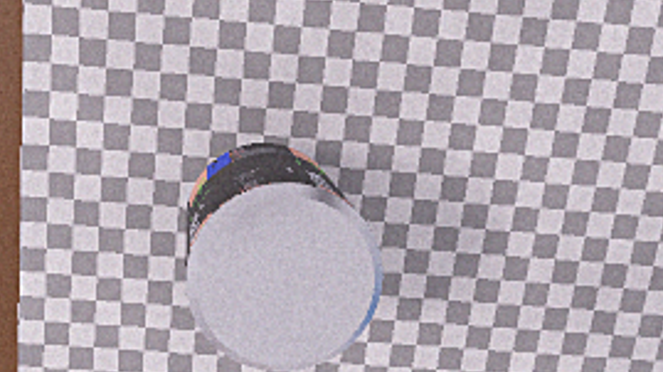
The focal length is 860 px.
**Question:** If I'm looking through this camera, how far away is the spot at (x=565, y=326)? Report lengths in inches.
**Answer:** 18.1 inches.

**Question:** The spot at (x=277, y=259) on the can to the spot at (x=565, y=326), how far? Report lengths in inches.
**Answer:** 8.2 inches.

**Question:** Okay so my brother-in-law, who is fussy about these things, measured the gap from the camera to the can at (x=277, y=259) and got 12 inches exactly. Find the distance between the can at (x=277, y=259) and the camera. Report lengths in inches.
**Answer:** 12 inches.

